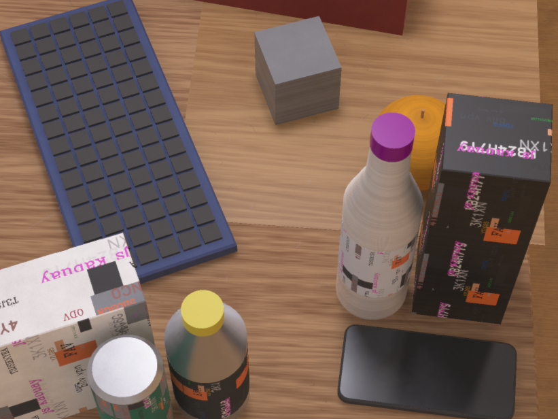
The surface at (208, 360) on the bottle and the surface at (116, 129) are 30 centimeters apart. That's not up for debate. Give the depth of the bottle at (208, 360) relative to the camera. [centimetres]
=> 87 centimeters.
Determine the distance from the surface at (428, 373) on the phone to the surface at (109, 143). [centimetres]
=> 35 centimeters.
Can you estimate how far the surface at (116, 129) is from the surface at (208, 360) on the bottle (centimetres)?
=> 30 centimeters.
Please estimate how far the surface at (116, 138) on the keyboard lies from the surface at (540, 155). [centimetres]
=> 41 centimeters.
